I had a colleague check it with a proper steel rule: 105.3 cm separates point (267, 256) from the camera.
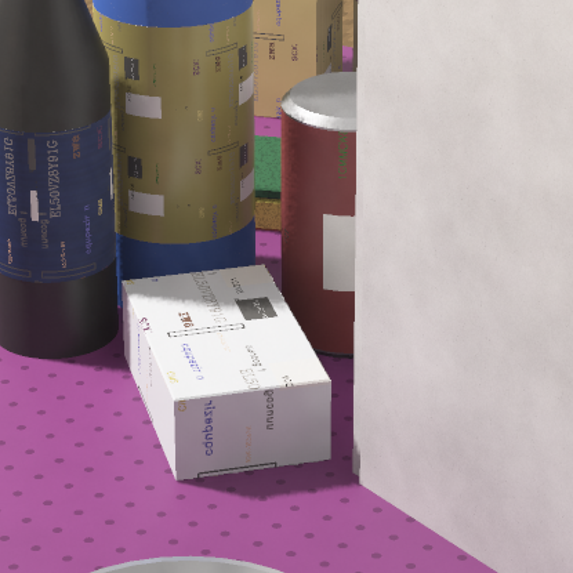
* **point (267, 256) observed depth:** 105.3 cm
